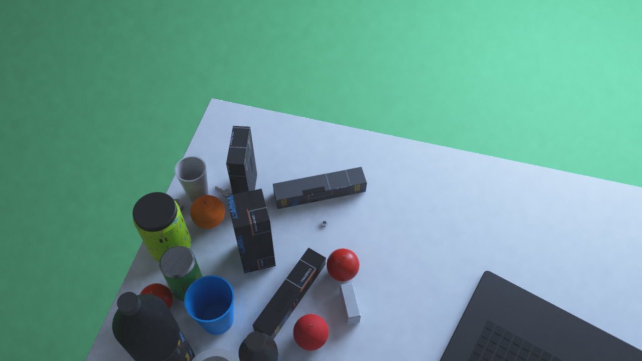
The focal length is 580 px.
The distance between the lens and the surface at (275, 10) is 282.3 cm.
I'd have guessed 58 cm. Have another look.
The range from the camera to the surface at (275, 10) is 282.3 cm.
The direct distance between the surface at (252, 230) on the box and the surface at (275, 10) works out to 200 cm.
